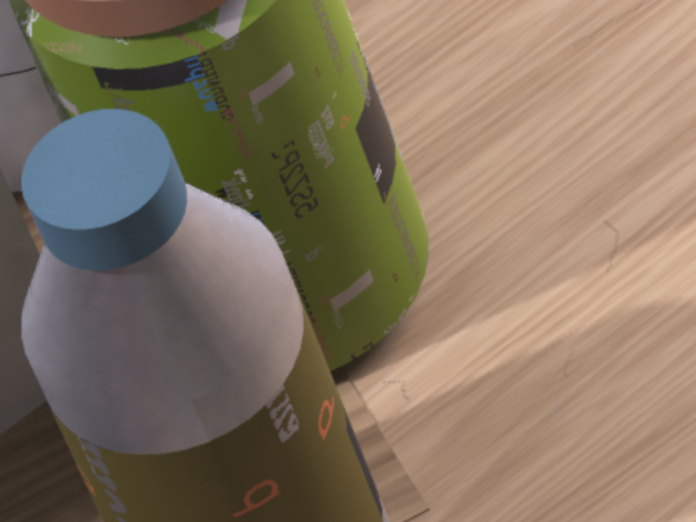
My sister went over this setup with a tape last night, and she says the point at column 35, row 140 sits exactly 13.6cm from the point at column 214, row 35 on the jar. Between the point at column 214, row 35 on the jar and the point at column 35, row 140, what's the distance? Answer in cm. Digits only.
13.6
